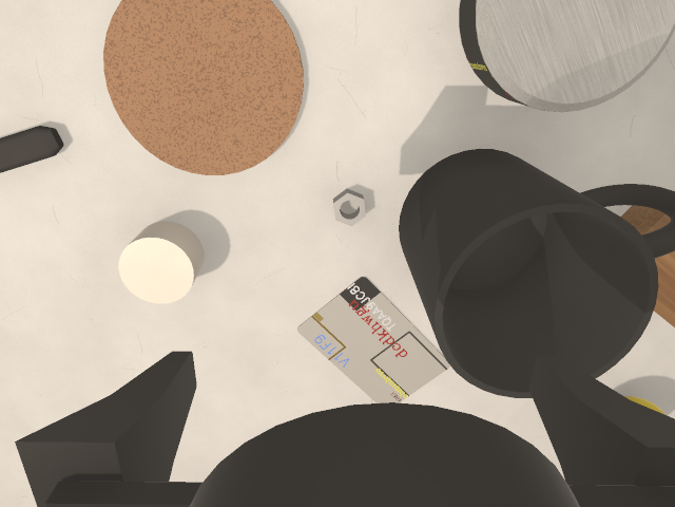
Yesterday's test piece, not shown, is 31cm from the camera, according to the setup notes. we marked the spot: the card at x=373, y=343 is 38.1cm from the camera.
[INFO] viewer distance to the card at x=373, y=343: 38.1cm
